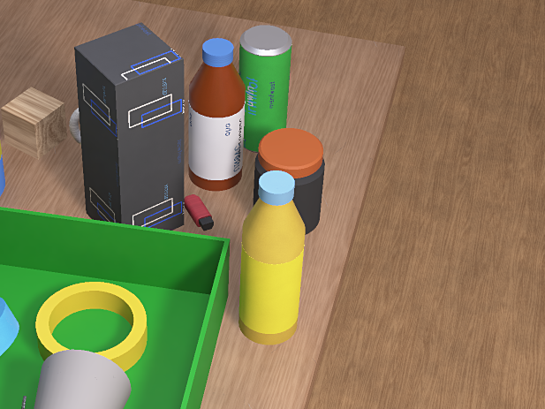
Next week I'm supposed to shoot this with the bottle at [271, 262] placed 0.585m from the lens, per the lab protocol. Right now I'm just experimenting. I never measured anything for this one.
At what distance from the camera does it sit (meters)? About 1.086m
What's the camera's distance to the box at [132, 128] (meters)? About 1.143m
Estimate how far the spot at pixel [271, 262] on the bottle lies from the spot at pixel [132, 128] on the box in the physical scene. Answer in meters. About 0.182m
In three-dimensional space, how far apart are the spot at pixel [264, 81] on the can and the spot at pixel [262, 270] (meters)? About 0.269m
